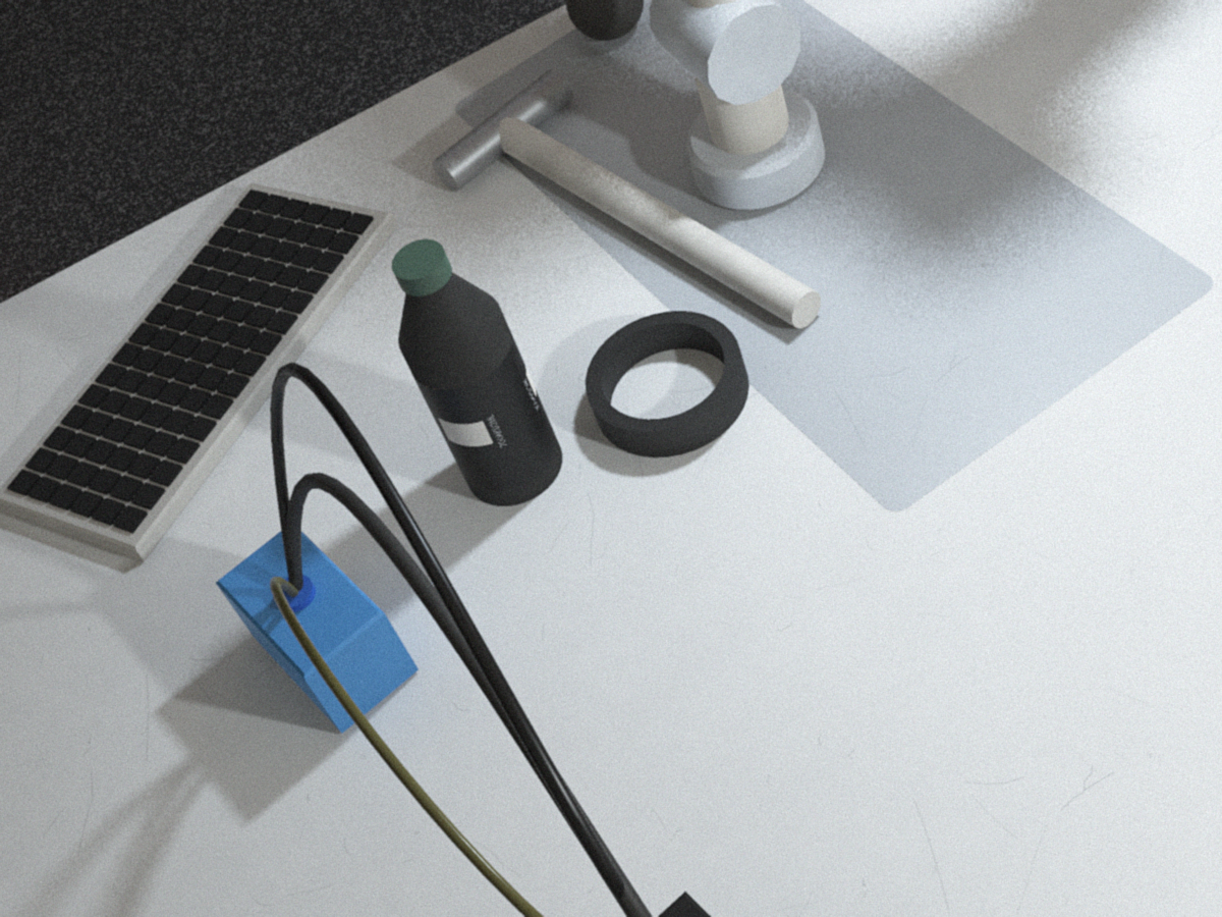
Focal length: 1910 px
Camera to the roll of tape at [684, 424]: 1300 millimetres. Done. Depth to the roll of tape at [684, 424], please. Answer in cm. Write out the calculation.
Depth = 130.0 cm (your figure)
Answer: 130.0 cm
